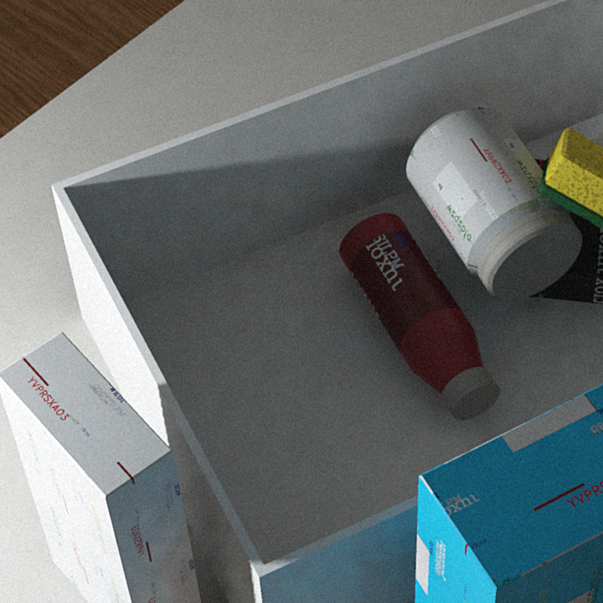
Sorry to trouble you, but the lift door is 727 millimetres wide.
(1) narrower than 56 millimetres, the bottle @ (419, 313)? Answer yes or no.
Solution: yes
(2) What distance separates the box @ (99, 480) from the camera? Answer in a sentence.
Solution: Relative to the camera, the box @ (99, 480) sits at a depth of 787 millimetres.
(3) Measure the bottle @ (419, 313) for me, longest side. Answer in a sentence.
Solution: The true length of the bottle @ (419, 313), not its pixel size, is 133 millimetres.
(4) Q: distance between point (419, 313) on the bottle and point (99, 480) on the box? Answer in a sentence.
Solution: Taking depth into account, point (419, 313) on the bottle and point (99, 480) on the box are 271 millimetres apart.
